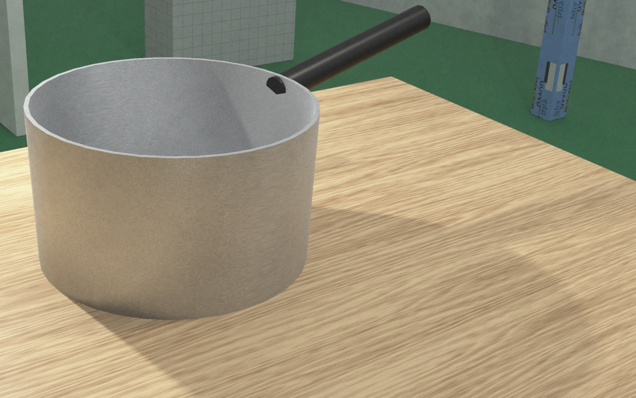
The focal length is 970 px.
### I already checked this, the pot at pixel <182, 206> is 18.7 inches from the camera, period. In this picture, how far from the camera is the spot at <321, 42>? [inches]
Roughly 120 inches

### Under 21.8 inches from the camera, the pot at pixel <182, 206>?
Yes

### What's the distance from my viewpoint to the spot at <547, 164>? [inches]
Roughly 28.6 inches

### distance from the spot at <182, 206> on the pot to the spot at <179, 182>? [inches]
Roughly 0.5 inches

